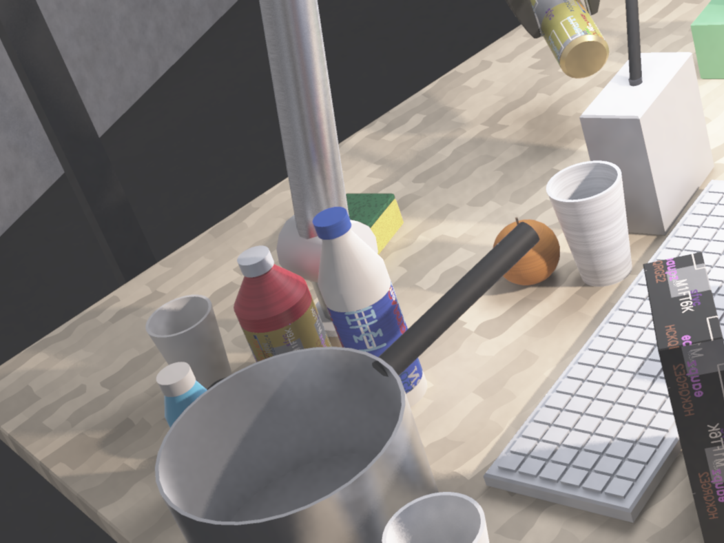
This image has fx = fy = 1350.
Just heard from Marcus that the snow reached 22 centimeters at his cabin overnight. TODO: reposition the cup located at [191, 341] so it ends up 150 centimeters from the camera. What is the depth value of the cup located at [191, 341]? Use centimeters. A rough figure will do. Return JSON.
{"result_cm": 125}
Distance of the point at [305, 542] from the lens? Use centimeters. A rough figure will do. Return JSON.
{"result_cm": 95}
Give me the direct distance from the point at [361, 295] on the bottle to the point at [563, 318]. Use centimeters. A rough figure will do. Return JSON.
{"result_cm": 21}
